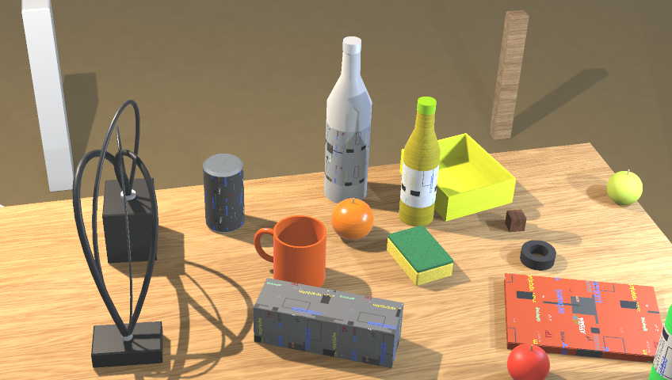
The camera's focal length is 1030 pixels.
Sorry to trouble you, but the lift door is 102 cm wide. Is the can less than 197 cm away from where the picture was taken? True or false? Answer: True.
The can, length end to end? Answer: Approx. 13 cm.
